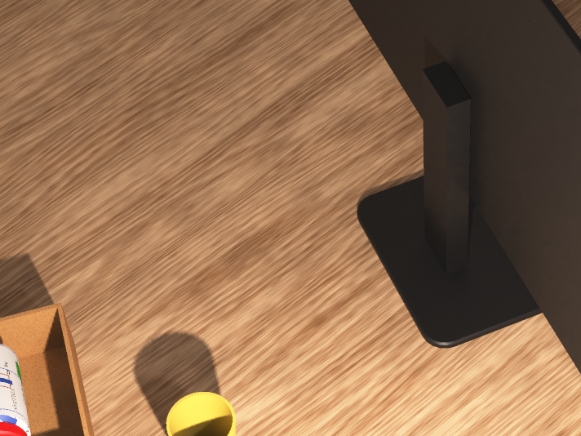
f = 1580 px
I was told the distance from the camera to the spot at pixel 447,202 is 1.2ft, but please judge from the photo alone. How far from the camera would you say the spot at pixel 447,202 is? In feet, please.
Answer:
5.3ft
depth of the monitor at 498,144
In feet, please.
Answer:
4.8ft
